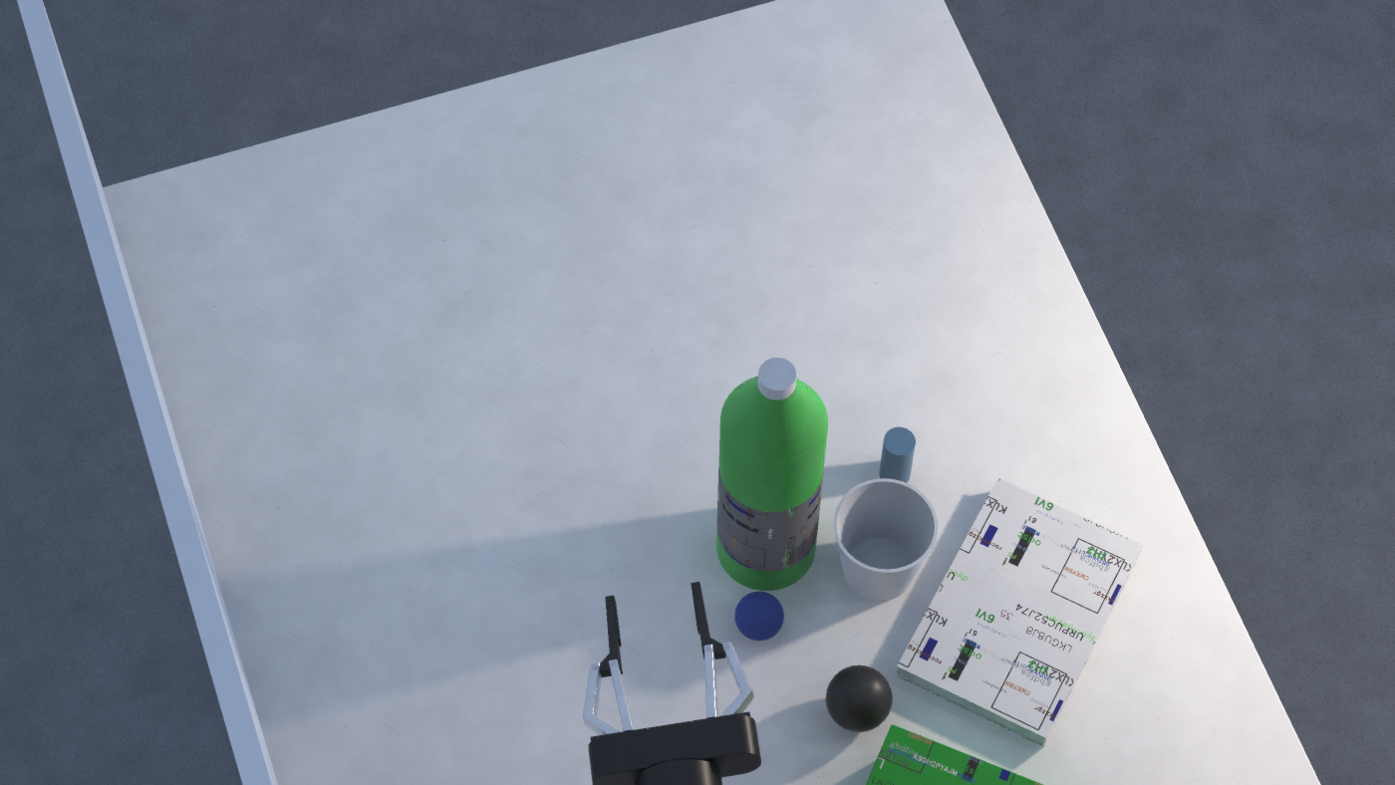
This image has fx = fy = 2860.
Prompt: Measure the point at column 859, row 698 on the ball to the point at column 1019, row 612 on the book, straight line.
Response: 18 cm.

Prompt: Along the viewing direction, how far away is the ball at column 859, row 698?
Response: 240 cm.

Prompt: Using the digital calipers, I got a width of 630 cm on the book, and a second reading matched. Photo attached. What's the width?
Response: It looks closer to 14 cm, so I'd double-check that 630 cm.

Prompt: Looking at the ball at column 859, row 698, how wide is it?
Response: 6 cm.

